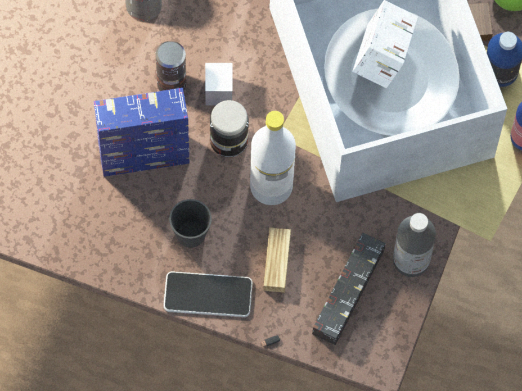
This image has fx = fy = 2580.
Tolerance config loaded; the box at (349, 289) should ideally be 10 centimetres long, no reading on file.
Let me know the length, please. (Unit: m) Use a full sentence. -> The span of the box at (349, 289) along its longest direction is 0.2 metres.
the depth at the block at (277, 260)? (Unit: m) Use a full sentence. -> The z-distance from the camera to the block at (277, 260) is 4.52 metres.
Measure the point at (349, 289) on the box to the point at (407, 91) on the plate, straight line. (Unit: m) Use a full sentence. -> The segment joining the point at (349, 289) on the box and the point at (407, 91) on the plate has a length of 0.37 metres.
